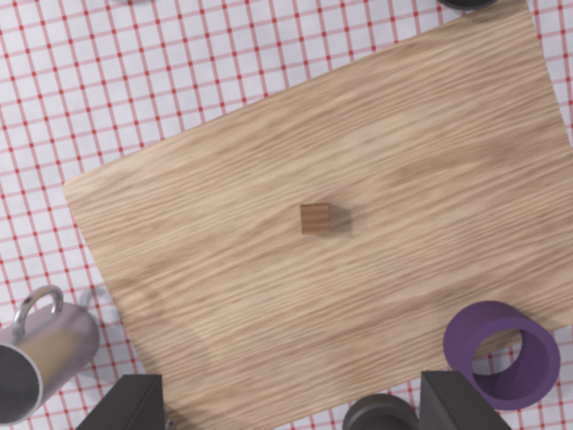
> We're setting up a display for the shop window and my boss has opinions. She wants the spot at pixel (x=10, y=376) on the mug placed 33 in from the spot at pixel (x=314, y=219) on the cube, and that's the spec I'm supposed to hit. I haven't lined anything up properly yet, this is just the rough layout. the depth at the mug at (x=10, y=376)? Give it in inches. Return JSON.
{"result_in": 16}
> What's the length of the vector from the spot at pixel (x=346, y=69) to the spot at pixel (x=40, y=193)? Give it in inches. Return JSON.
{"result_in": 14}
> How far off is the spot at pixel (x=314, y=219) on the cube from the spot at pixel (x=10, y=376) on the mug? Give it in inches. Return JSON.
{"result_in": 14}
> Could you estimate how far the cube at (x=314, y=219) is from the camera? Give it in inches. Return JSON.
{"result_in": 15.4}
